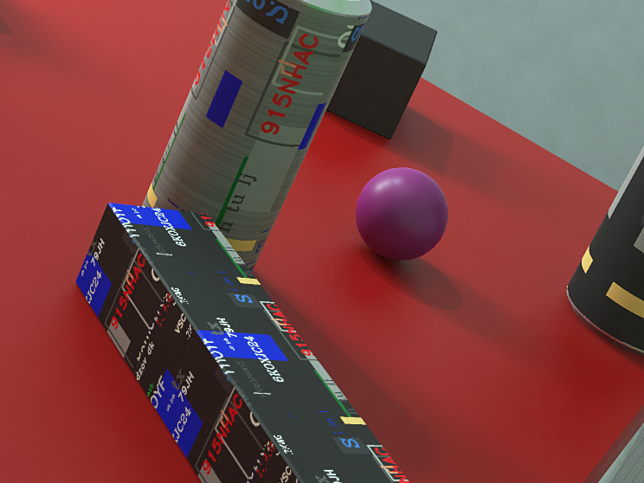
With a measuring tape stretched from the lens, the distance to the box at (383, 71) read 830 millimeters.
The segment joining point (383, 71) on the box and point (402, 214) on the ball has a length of 143 millimeters.
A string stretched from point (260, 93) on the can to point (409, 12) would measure 2324 millimeters.
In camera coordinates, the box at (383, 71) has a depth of 830 millimeters.
